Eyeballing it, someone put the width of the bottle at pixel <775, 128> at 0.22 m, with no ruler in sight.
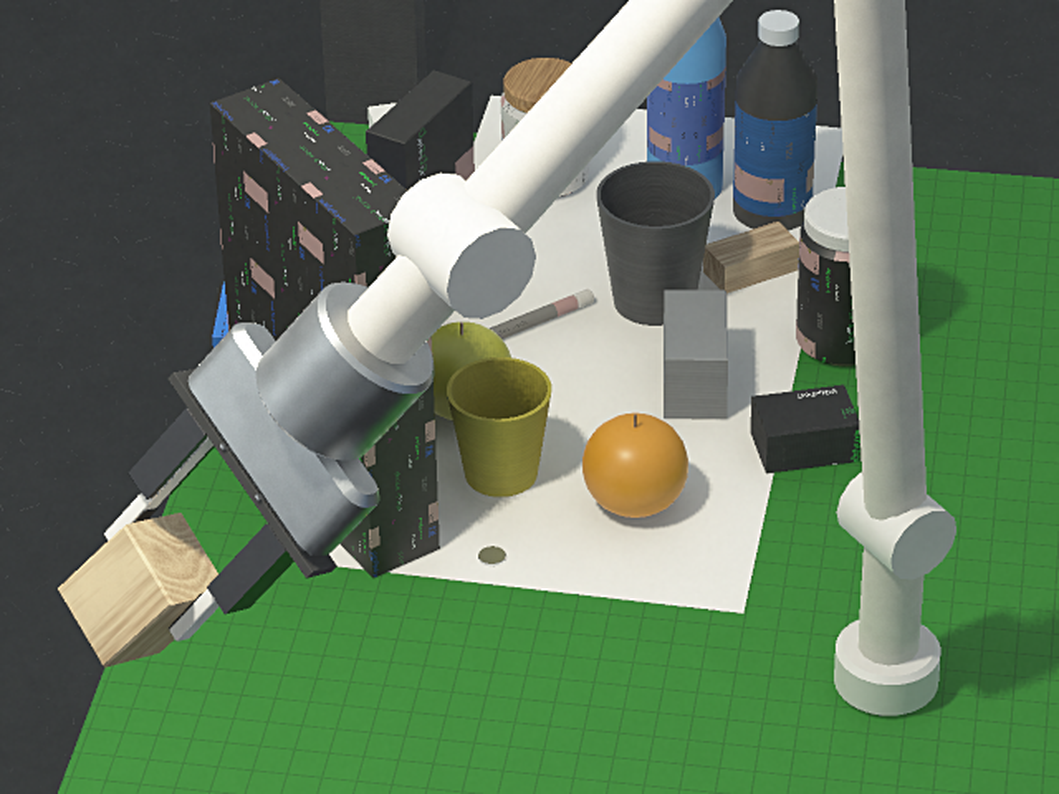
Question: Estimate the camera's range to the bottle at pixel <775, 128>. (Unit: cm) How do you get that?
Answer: Actual span ≈ 6.0 cm
Edge pixels: (735, 118), (814, 120)
Apparent span = √((814 − 735)² + (120 − 118)²) = 79 px
Focal length ≈ 3540 px
Depth = focal length × actual span / apparent span = 3540 × 6.0 / 79 = 268.9 cm
